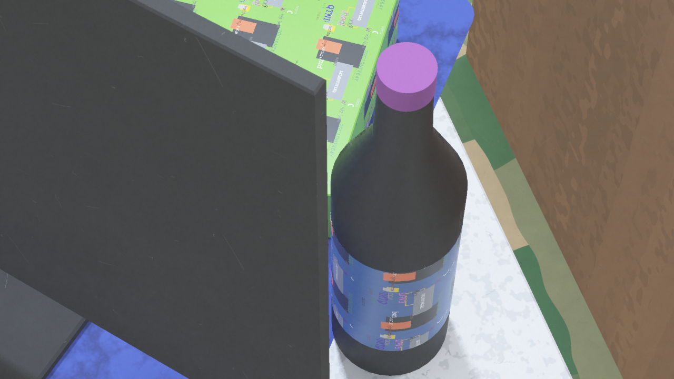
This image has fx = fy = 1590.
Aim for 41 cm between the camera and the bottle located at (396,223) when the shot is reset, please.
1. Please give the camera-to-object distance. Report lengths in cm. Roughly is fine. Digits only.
85
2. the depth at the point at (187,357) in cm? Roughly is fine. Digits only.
89
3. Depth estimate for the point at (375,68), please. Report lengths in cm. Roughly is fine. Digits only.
107
